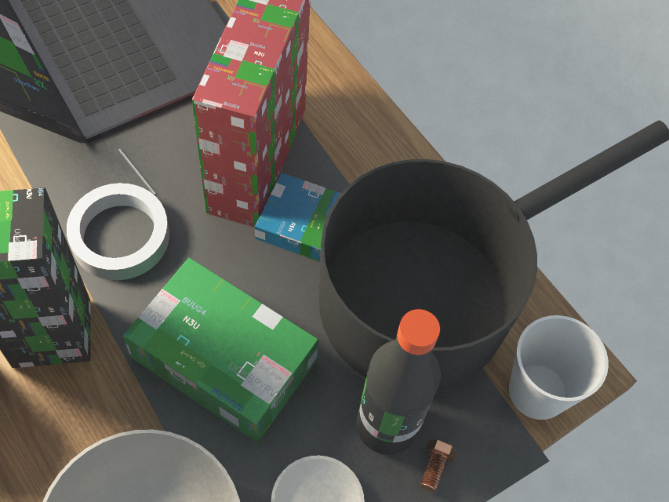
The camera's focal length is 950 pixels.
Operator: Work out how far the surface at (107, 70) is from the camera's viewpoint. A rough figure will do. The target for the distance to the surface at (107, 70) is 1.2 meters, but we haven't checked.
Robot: 1.08 meters or so.
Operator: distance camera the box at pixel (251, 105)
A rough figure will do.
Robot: About 0.84 meters from the camera.
